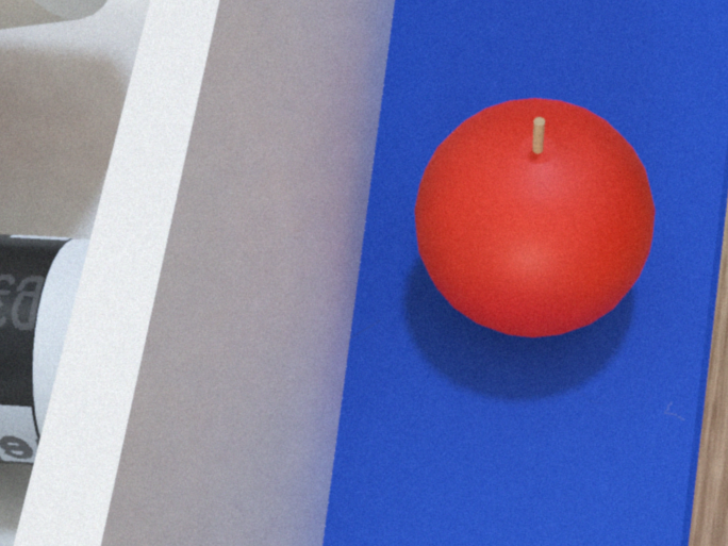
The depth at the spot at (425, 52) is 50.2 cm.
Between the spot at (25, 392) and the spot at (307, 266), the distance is 8.3 cm.
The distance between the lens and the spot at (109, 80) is 50 cm.
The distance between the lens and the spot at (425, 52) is 50.2 cm.
